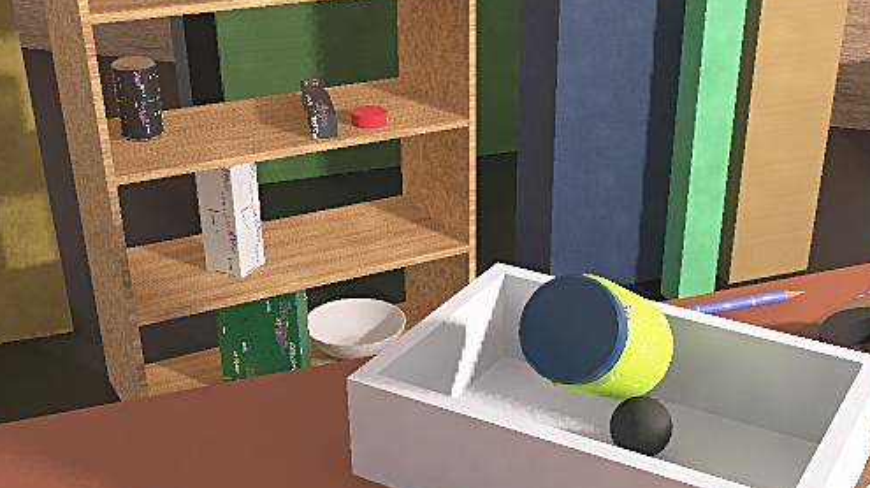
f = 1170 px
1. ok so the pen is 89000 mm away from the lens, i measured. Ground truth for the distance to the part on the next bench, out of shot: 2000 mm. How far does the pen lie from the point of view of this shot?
Roughly 1005 mm. The 89000 mm figure must have the wrong number or unit.
